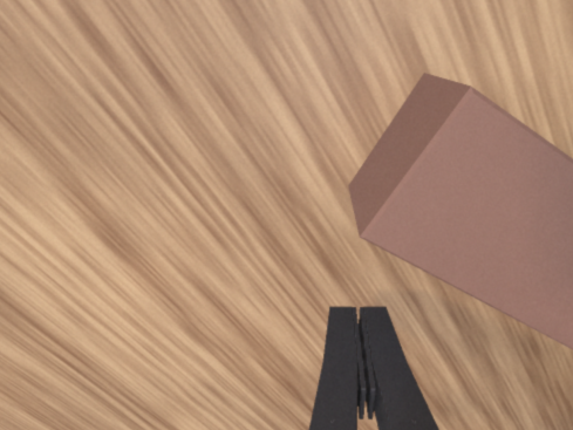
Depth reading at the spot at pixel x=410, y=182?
2.7in
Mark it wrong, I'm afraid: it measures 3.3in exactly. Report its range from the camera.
3.3in
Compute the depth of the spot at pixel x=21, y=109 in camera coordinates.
5in
